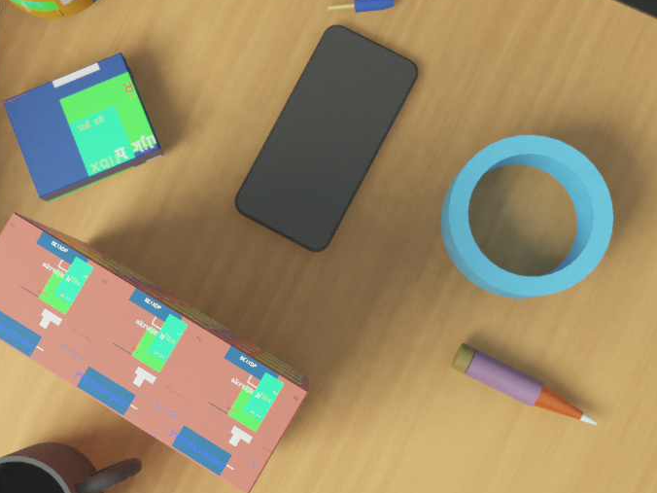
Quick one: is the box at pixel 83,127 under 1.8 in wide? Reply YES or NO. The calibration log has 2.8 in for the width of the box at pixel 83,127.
NO.

